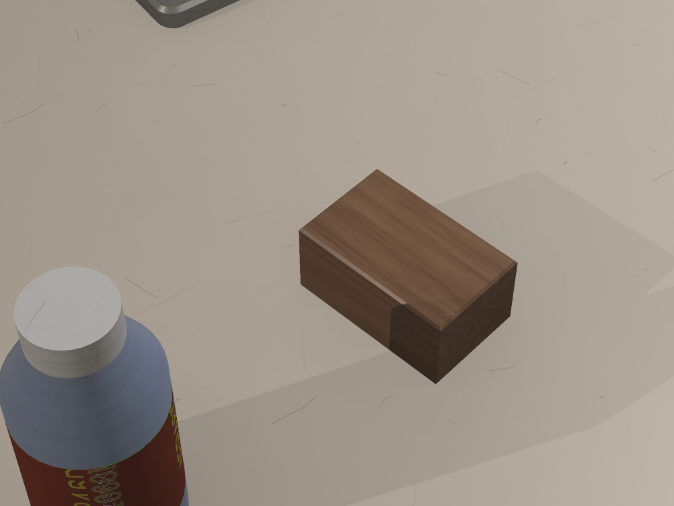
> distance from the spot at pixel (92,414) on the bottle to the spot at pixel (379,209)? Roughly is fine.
16 cm
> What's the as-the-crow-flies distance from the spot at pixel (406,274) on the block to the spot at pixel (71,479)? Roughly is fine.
15 cm
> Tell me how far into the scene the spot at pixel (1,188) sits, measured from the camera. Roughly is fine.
59 cm
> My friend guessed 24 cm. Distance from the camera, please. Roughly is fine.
59 cm
